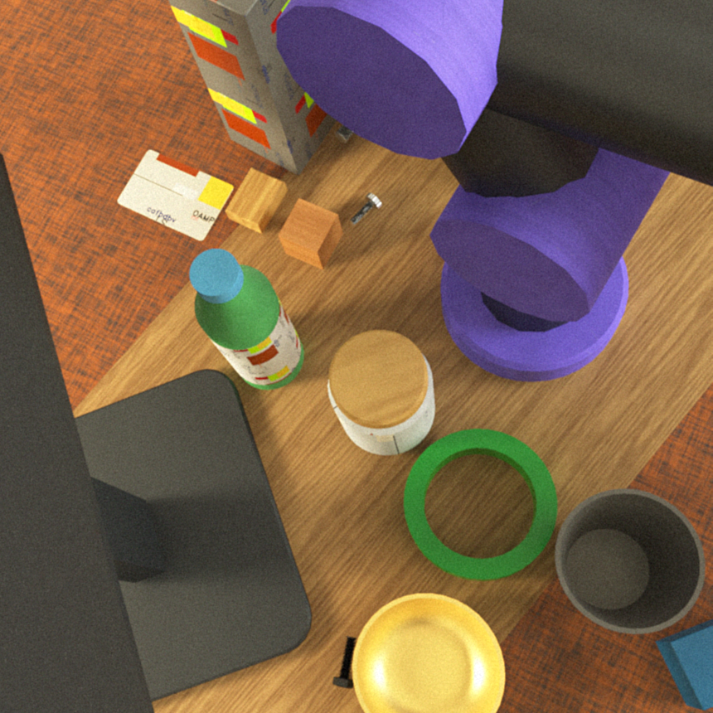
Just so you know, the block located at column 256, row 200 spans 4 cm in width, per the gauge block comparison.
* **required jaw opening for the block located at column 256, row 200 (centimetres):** 4
